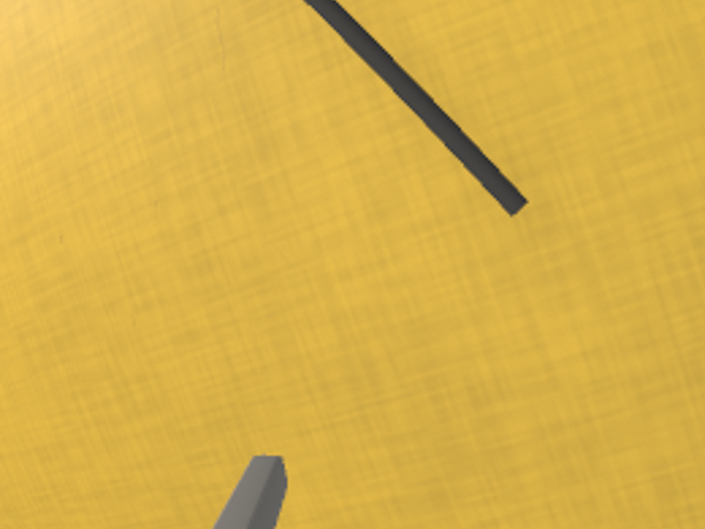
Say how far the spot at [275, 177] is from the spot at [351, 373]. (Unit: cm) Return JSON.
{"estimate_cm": 5.5}

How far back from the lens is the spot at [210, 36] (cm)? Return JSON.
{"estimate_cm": 21.1}

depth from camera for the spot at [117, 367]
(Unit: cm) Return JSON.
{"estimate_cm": 24.1}

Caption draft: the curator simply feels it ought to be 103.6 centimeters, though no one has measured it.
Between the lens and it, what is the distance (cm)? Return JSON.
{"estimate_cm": 24.1}

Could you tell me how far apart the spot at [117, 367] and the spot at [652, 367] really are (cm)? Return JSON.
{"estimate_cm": 15.7}

